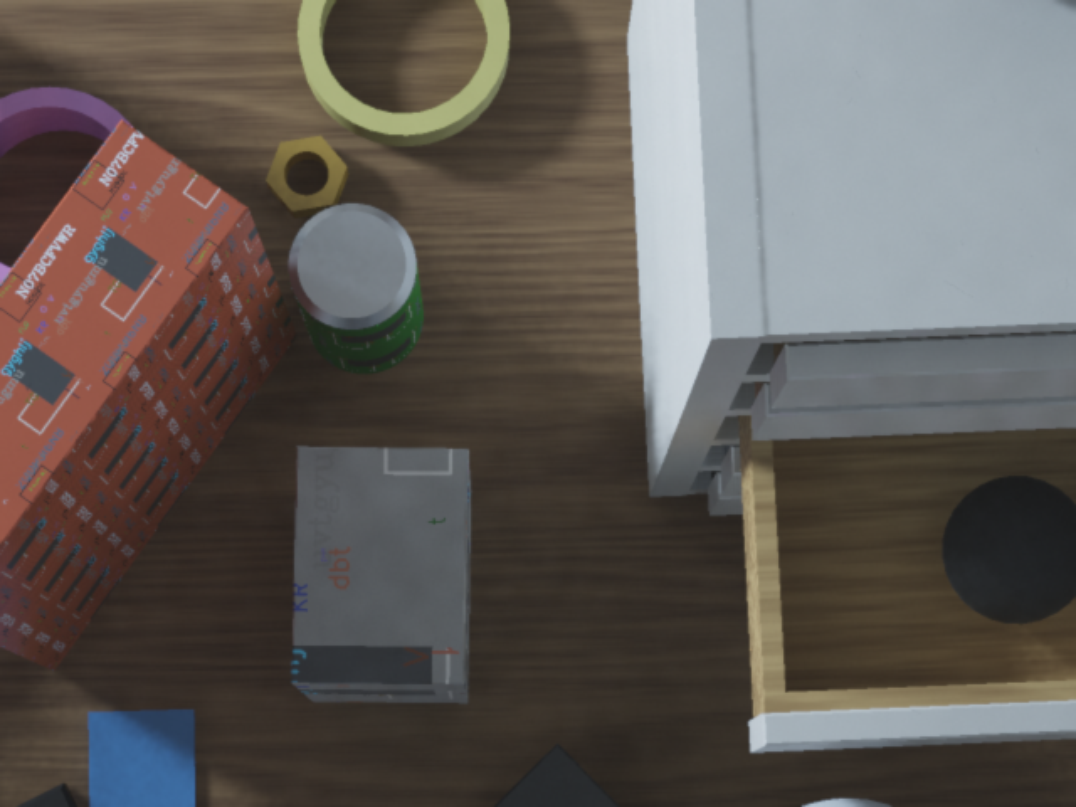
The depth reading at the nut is 1.51 m.
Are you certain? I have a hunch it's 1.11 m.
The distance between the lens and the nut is 1.51 m.
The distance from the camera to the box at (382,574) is 1.35 m.
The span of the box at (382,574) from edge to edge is 0.07 m.
